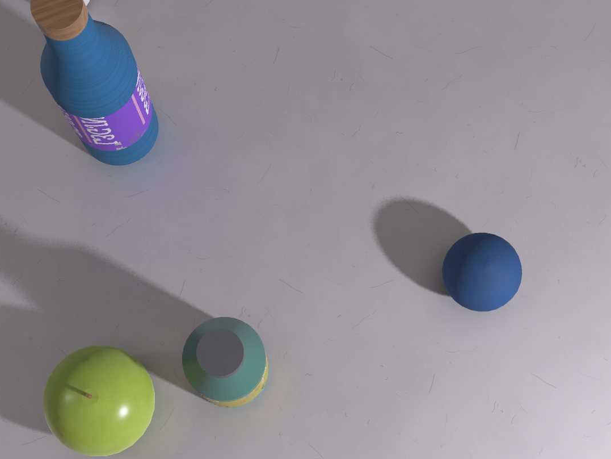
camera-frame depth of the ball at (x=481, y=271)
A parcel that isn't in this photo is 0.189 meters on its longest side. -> About 0.796 meters
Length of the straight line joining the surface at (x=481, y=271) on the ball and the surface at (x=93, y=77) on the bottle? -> About 0.295 meters
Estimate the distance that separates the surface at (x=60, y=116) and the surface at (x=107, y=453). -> About 0.264 meters
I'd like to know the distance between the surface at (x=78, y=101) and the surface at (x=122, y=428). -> About 0.219 meters
